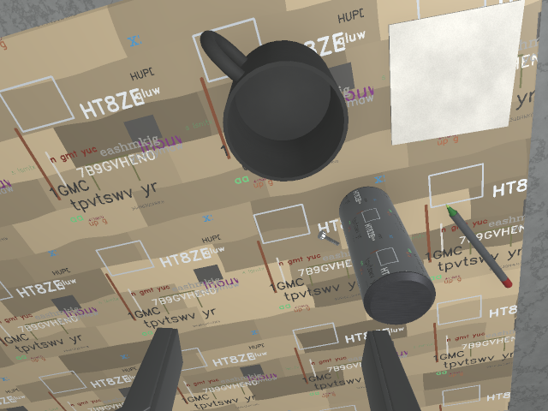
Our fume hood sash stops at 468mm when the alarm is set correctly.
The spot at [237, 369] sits 542mm from the camera.
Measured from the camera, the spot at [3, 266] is 446mm away.
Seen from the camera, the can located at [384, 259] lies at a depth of 300mm.
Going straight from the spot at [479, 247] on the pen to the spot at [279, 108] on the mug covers 259mm.
